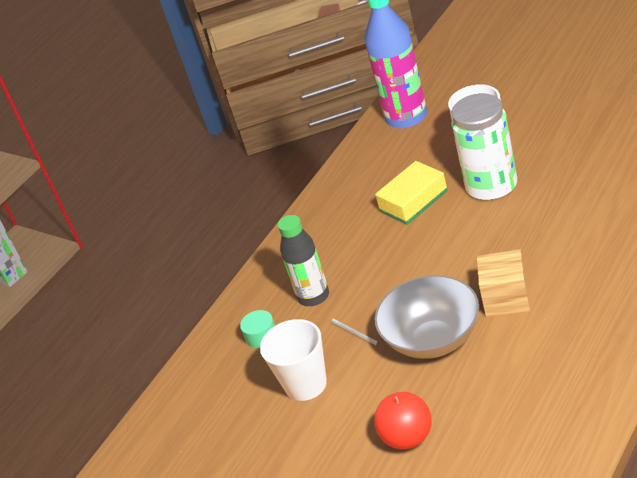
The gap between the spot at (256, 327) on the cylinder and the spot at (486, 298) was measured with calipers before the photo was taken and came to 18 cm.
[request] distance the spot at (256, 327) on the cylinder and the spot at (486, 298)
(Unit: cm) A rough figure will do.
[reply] That's given as 18 cm.
